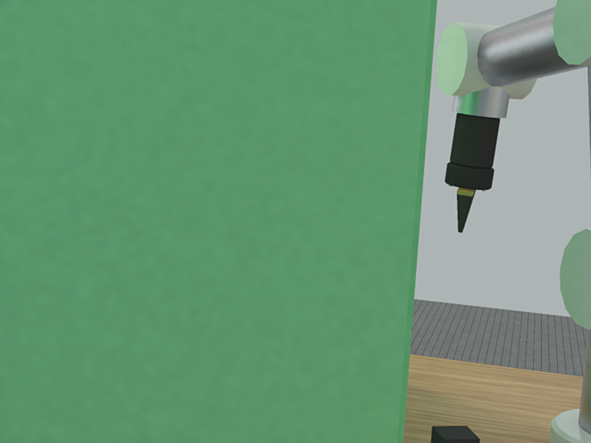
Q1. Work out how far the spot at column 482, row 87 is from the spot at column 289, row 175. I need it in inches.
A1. 18.7 inches or so.

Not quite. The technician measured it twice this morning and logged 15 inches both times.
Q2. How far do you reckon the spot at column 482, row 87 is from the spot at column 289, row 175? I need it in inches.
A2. 15 inches

